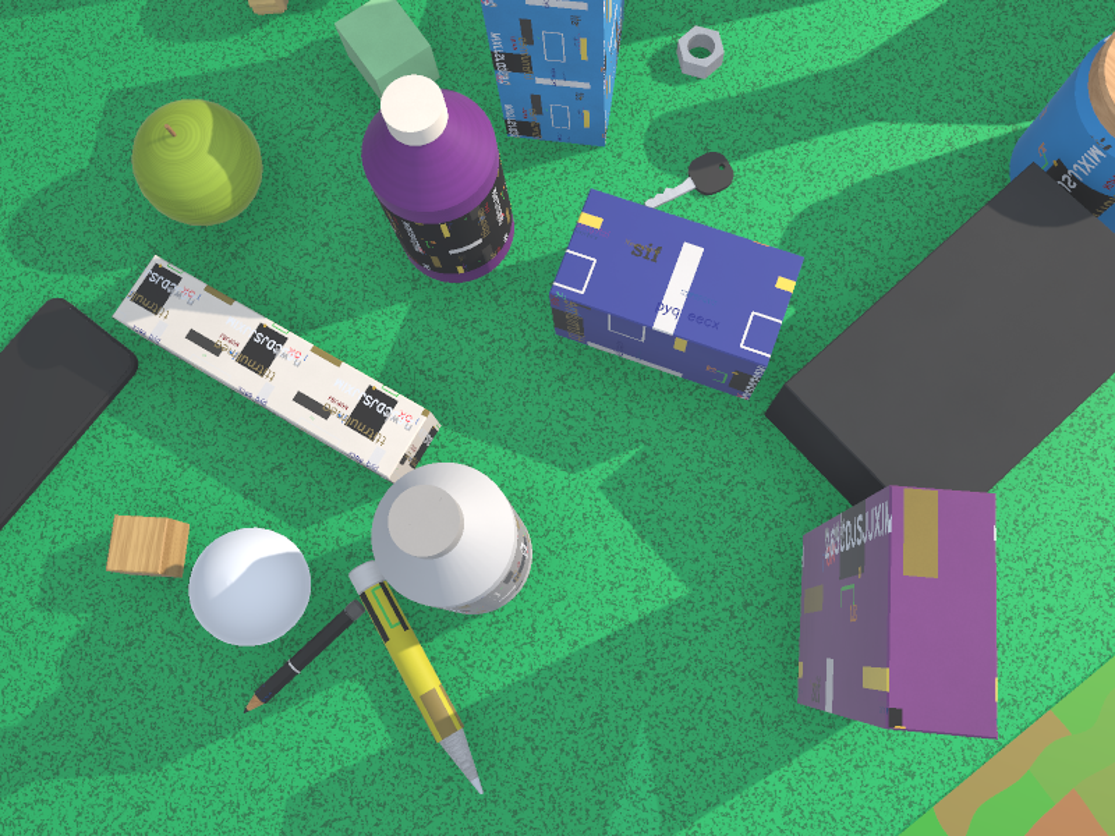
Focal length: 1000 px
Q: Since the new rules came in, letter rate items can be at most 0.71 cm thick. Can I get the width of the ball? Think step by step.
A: Depth ≈ 52.0 cm
Edge pixels: (190, 587), (310, 587)
Size in the image = 310 - 190 = 120 px
Actual size = depth * size in the image / focal length = 52.0 * 120 / 1000 = 6.2 cm
